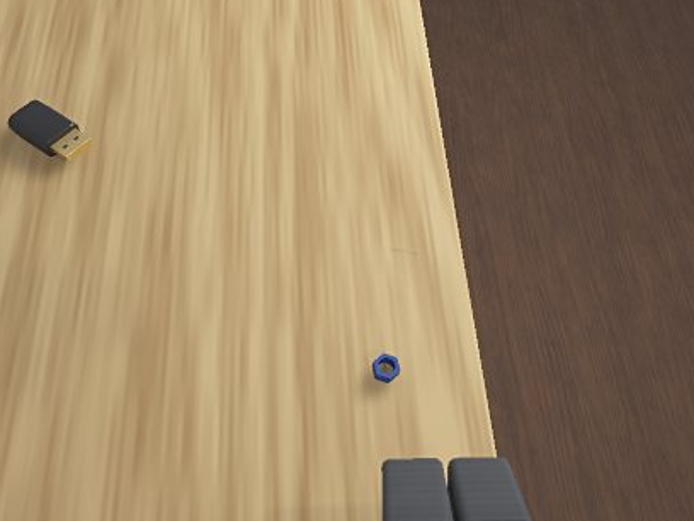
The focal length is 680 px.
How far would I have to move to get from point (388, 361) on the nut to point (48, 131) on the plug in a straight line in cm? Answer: 17.4
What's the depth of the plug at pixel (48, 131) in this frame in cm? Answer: 30.1
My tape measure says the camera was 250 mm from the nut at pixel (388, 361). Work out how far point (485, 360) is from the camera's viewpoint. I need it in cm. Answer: 116.3
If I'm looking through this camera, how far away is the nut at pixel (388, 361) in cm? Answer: 25
